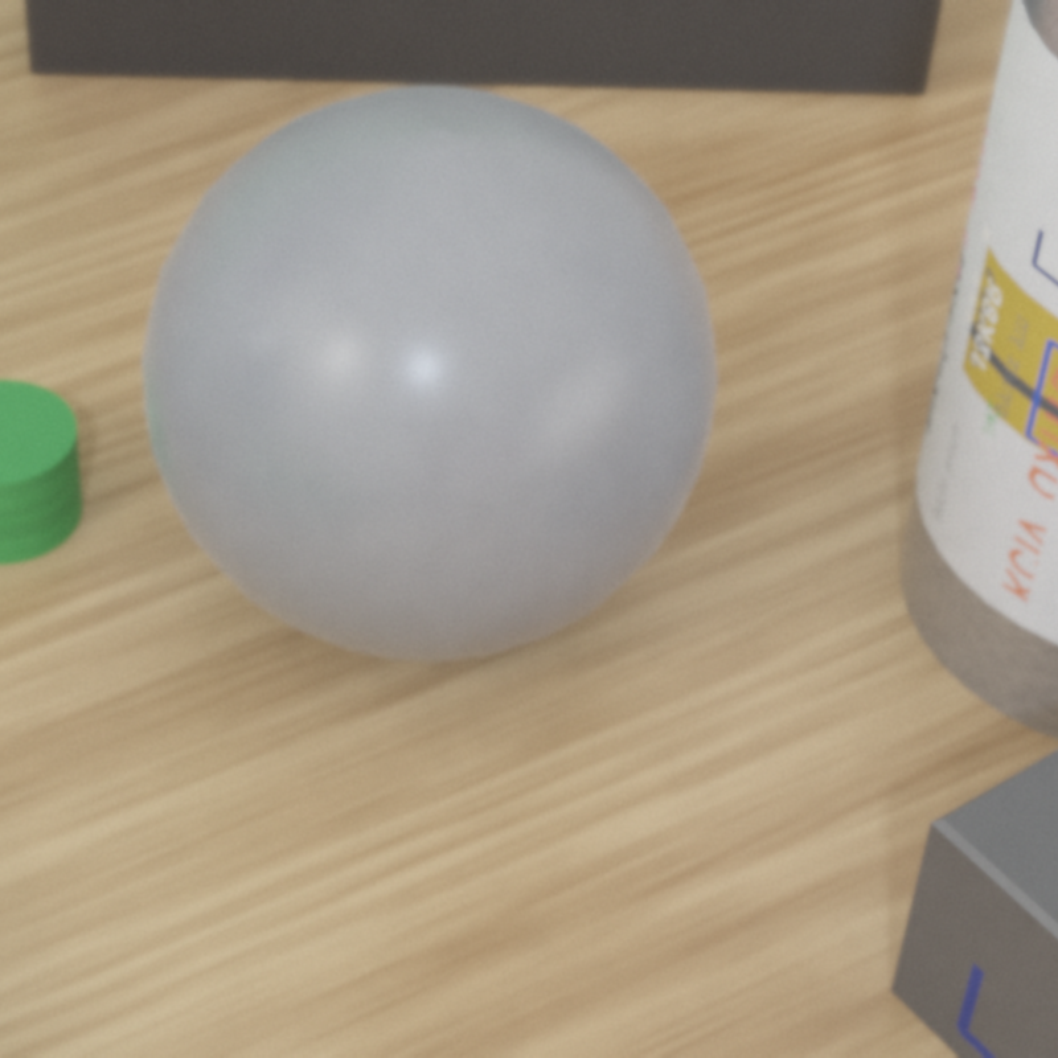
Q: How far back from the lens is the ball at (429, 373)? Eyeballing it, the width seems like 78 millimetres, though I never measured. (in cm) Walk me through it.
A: Actual size ≈ 6.5 cm
Edges: (227, 575), (632, 170)
Size in pixels = √((632 − 227)² + (575 − 170)²) = 573 px
Focal length ≈ 2710 px
Distance = focal length × actual size / size in pixels = 2710 × 6.5 / 573 = 30.7 cm
